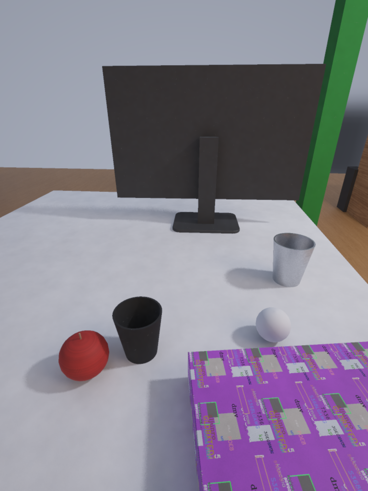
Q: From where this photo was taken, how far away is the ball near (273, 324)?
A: I'd estimate 42.5 centimetres.
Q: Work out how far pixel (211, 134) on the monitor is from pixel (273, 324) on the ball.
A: That's roughly 59 centimetres.
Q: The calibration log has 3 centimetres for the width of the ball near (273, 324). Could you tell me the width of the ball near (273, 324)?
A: 3 centimetres, as you mentioned.
